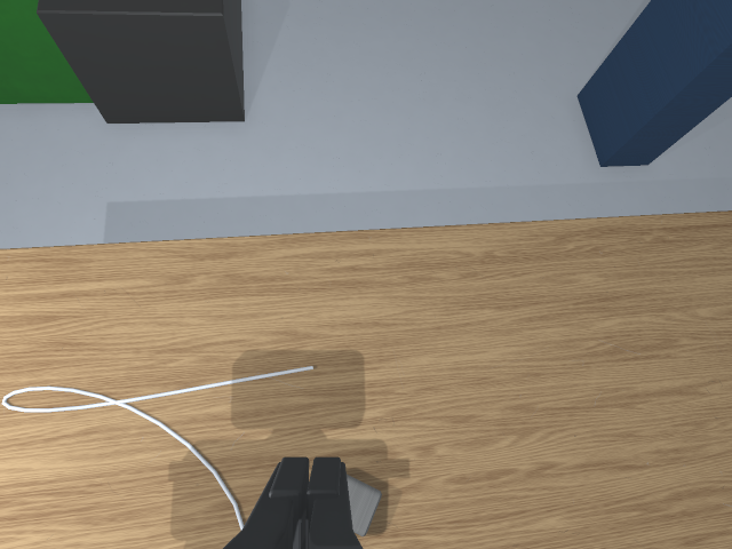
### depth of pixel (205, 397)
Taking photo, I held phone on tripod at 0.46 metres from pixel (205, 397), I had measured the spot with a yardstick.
0.46 metres

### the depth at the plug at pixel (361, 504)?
Approximately 0.427 metres

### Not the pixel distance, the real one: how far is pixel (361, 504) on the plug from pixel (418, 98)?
Approximately 1.535 metres

